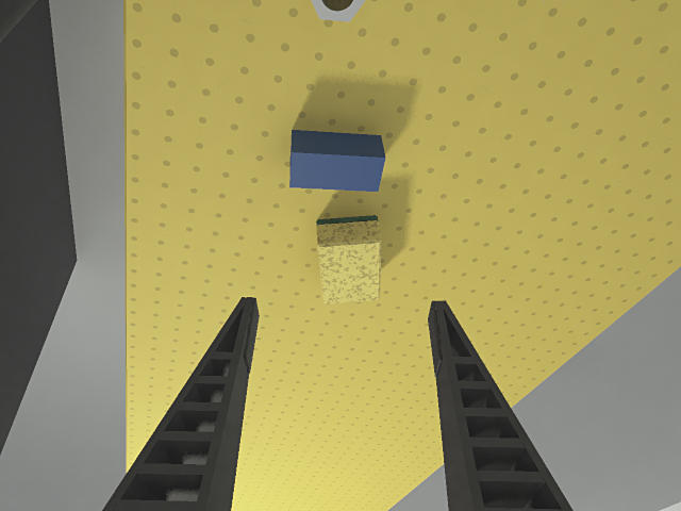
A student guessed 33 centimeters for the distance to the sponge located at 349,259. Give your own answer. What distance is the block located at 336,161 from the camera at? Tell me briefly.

I'd estimate 36.8 centimeters.

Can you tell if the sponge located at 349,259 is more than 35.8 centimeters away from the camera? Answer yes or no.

Yes.

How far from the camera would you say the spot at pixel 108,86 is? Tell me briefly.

Looks like 128.1 centimeters.

